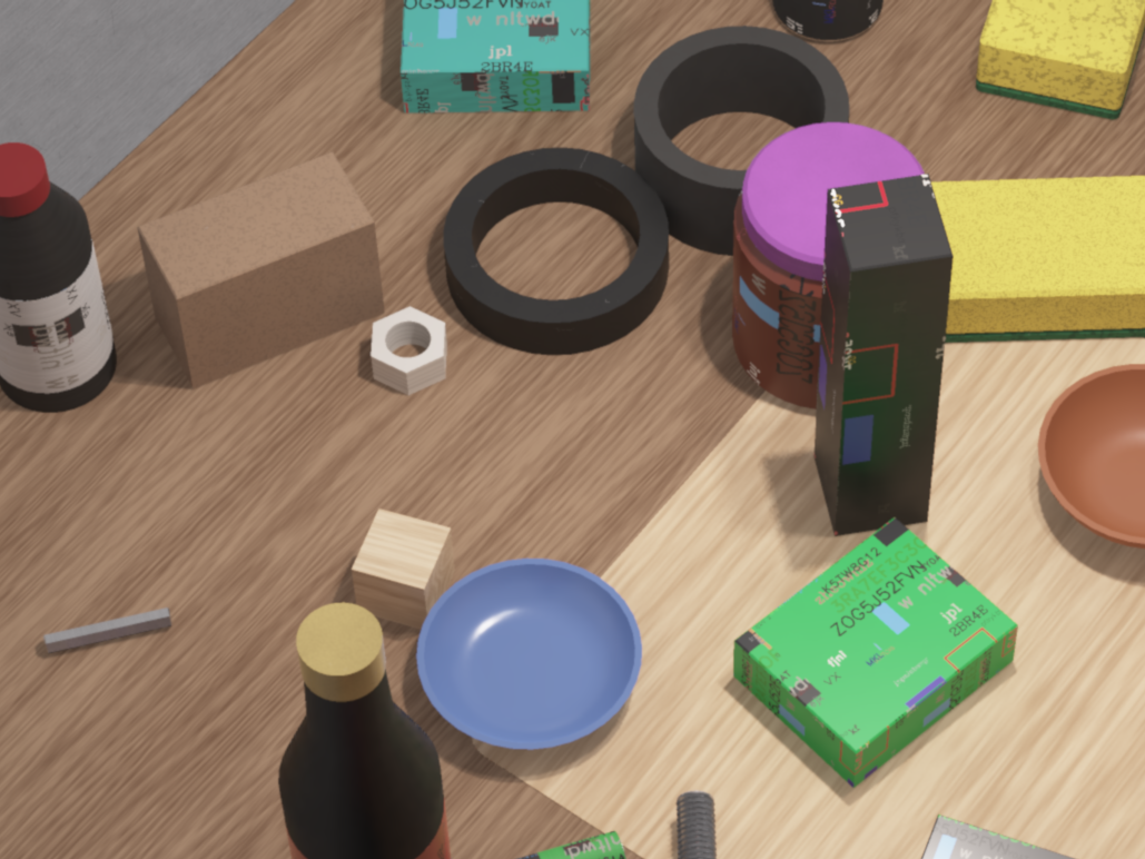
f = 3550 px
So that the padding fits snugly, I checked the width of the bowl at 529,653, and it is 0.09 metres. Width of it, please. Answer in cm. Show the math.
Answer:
Real size ≈ 9.0 cm, as given
No estimate is needed, so the answer is 9.0 cm.
